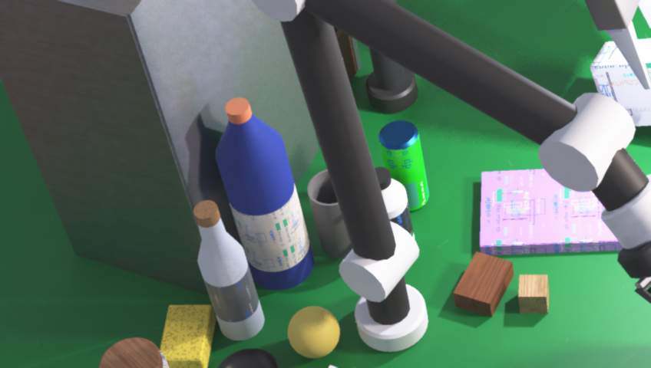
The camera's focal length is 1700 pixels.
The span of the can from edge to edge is 5 centimeters.
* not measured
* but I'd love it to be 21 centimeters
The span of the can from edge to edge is 5 centimeters.
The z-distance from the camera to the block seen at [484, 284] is 220 centimeters.
